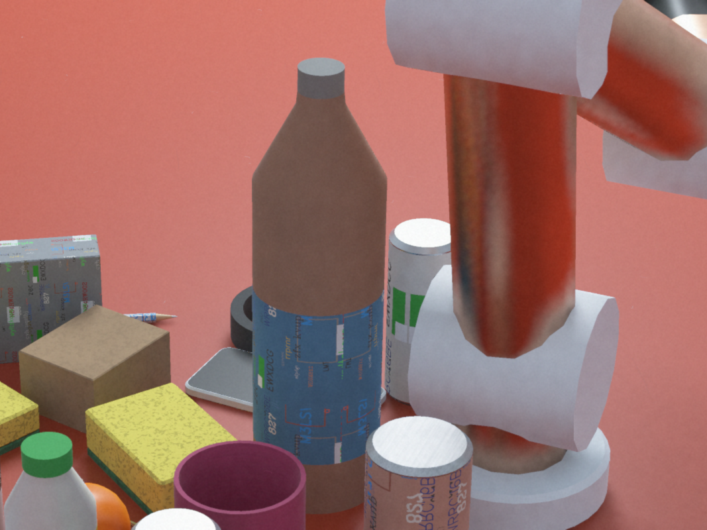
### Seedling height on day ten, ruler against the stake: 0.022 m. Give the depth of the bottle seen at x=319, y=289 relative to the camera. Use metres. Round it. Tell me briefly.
Roughly 1.3 m from the viewpoint.

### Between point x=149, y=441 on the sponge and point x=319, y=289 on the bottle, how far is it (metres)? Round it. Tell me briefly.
It's about 0.2 m.

